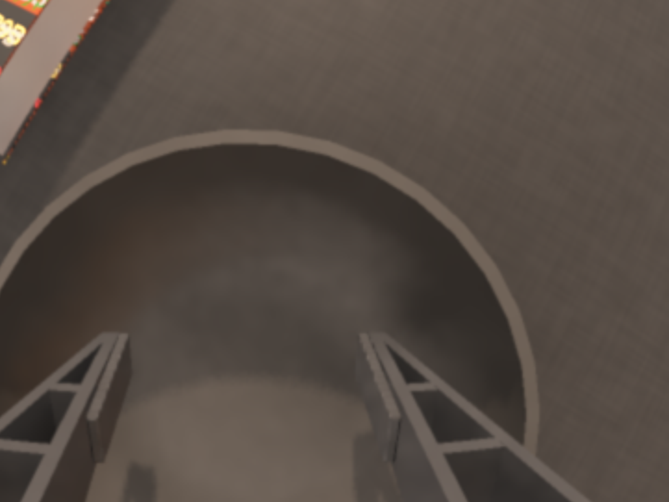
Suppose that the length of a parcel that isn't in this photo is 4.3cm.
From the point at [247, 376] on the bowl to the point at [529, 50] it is 12cm.
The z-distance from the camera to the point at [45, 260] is 13cm.
